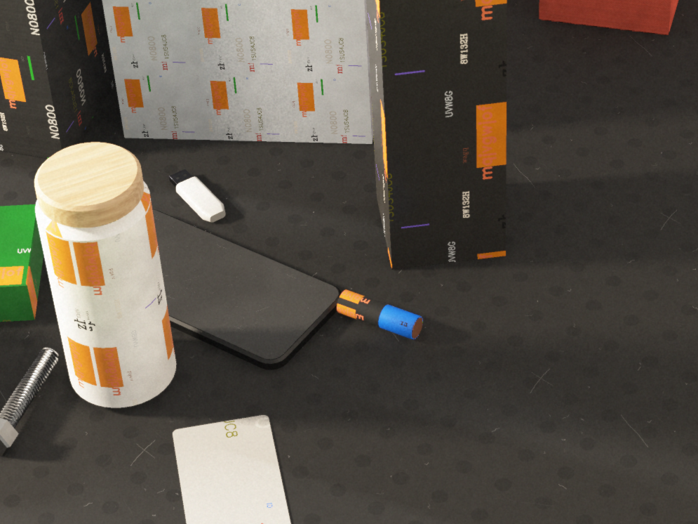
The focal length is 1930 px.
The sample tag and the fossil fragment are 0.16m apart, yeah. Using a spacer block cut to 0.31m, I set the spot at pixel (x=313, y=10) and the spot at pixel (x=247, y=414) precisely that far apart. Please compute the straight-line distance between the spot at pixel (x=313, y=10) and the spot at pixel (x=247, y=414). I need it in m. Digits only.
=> 0.31
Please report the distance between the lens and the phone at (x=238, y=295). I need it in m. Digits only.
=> 1.337
